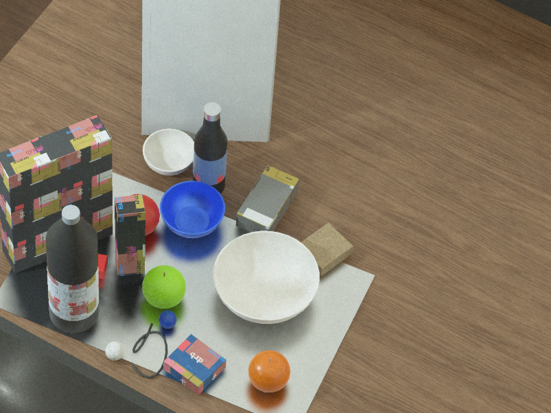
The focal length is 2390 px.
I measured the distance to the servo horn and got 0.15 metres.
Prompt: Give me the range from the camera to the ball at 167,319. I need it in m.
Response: 4.2 metres

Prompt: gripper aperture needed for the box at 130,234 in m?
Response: 0.05 metres

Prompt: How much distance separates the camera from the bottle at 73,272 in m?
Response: 4.05 metres

